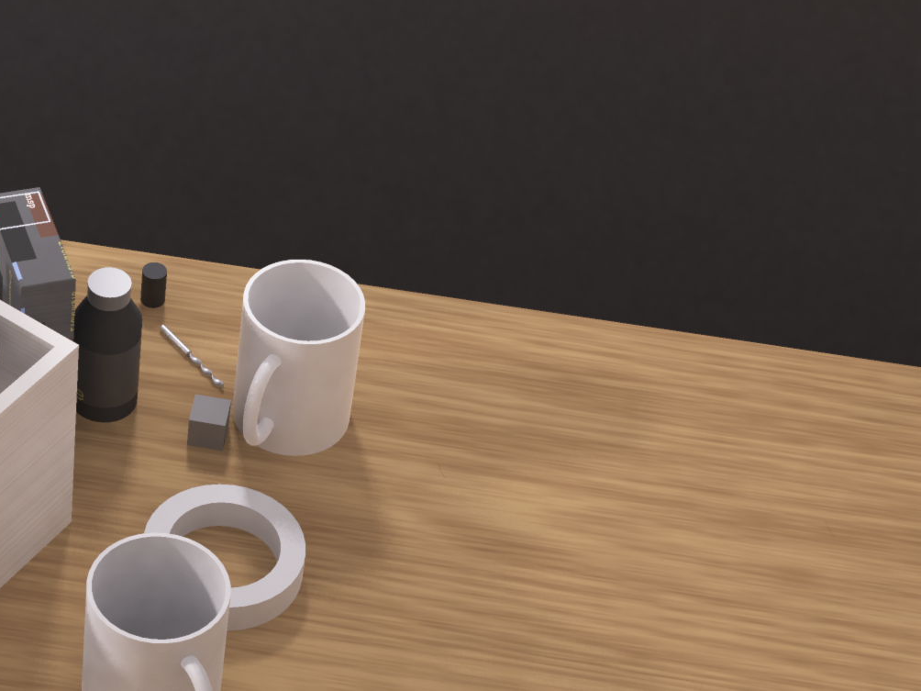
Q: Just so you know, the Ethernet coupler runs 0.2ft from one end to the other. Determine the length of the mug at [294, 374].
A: about 0.5ft
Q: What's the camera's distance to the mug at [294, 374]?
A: about 6.2ft
